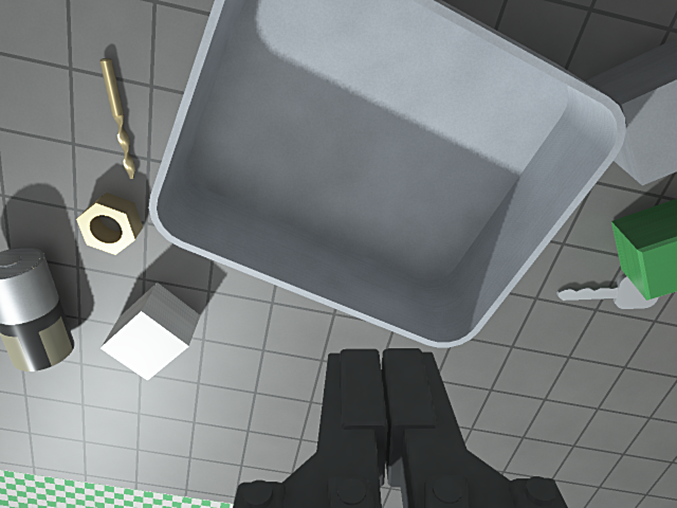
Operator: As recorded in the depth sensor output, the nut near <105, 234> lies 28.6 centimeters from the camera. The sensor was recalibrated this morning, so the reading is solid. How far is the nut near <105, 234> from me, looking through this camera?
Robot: 28.6 centimeters.
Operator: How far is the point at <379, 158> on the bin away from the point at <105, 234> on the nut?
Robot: Approximately 14.9 centimeters.
